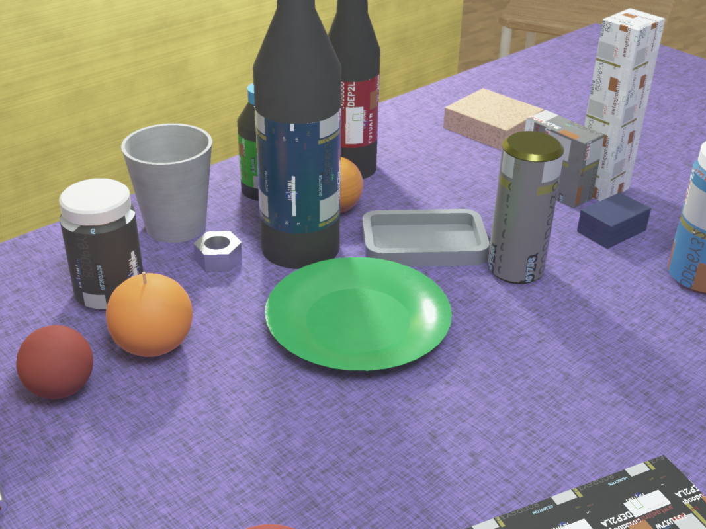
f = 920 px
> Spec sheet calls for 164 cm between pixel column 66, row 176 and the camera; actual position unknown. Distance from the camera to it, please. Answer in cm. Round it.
124 cm.
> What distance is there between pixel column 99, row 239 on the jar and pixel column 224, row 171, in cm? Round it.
28 cm.
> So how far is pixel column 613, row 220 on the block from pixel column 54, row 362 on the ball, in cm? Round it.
53 cm.
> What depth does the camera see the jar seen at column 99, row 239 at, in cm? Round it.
76 cm.
